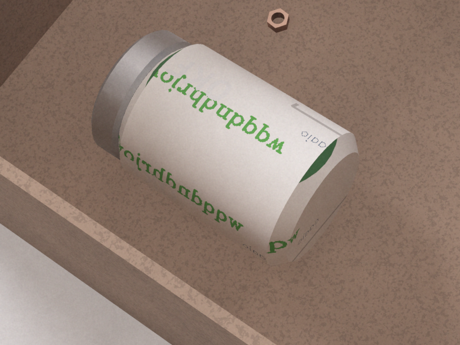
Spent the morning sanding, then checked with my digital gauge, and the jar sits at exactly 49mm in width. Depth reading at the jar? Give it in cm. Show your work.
Actual size ≈ 4.9 cm (your figure)
Opposite edges: (181, 206), (263, 80)
Size in pixels = sqrt((263 - 181)^2 + (206 - 80)^2) = 150 px
Focal length ≈ 1070 px
Depth = focal length * actual size / size in pixels = 1070 * 4.9 / 150 = 35.0 cm
